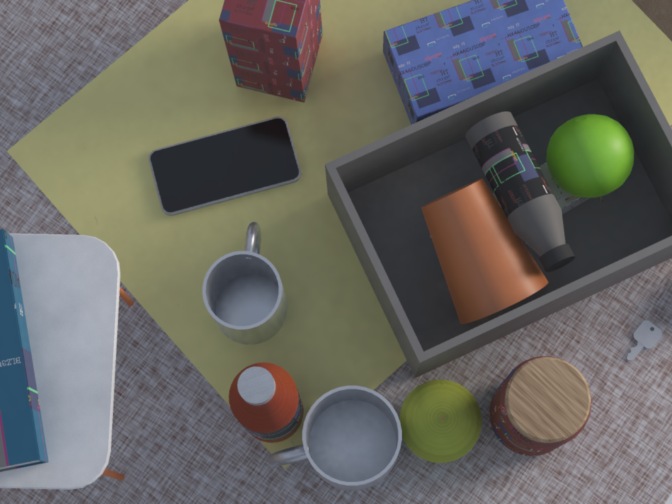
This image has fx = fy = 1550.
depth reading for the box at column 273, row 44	1.38 m.
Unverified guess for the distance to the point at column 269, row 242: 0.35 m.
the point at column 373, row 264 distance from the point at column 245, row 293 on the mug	0.17 m.
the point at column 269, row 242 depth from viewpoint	1.52 m.
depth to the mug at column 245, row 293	1.5 m.
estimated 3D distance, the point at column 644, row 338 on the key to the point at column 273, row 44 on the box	0.46 m.
